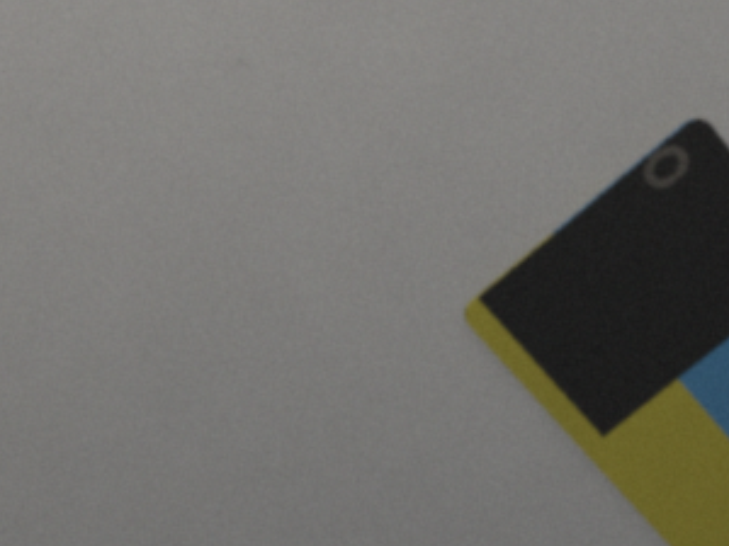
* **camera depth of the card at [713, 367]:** 19 centimeters
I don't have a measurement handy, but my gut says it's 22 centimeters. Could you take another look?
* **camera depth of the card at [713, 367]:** 19 centimeters
